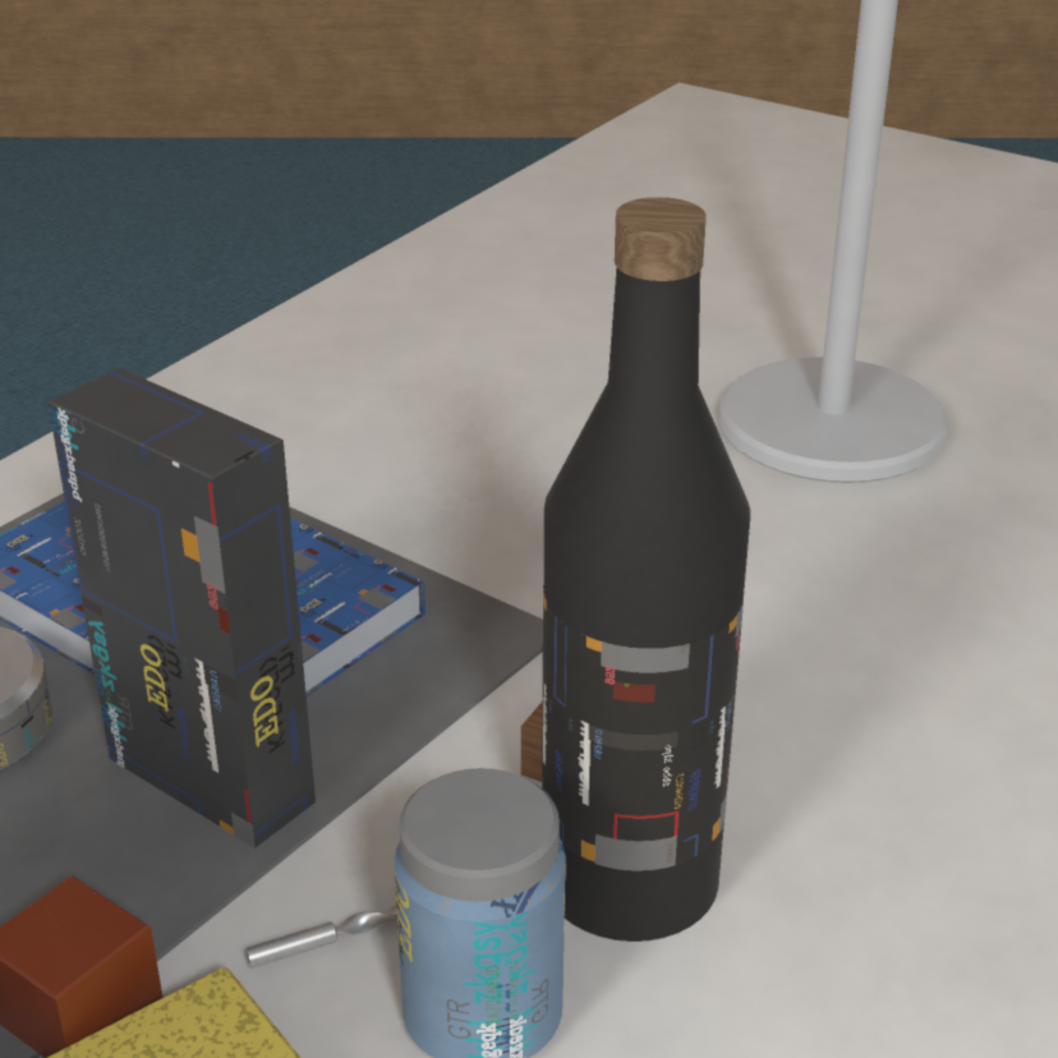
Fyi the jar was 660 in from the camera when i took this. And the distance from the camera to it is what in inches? Roughly 23.7 in. The 660 in figure must have the wrong number or unit.
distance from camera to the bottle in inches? 24.1 in
